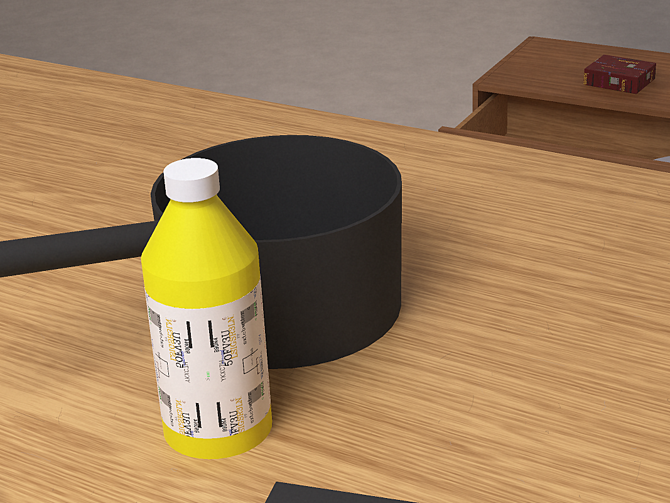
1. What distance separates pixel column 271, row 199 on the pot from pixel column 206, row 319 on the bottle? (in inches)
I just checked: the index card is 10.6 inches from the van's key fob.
roughly 10.3 inches
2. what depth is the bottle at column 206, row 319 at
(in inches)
Around 28.5 inches.
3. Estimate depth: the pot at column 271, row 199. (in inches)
Roughly 38.4 inches from the viewpoint.
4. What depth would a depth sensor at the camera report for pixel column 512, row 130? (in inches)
Close to 82.2 inches.
